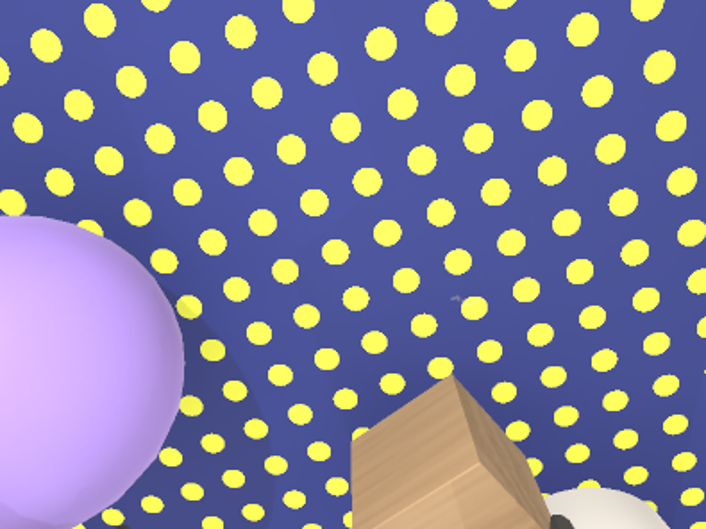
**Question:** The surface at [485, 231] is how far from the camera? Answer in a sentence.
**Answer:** Relative to the camera, the surface at [485, 231] sits at a depth of 13 cm.

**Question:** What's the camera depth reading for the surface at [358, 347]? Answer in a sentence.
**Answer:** The depth at the surface at [358, 347] is 14 cm.

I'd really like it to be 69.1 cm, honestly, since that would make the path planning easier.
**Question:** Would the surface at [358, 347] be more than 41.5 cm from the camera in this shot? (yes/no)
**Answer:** No.

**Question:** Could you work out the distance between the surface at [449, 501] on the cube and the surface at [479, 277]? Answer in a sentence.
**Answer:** The vector from the surface at [449, 501] on the cube to the surface at [479, 277] has a length of 5 cm.

